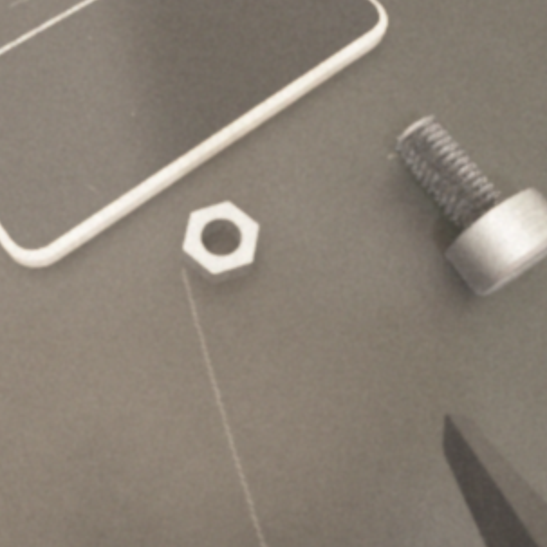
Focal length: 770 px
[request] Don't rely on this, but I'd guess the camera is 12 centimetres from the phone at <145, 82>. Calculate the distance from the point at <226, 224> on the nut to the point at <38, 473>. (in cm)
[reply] 8
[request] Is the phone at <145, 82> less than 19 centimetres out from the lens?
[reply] nope
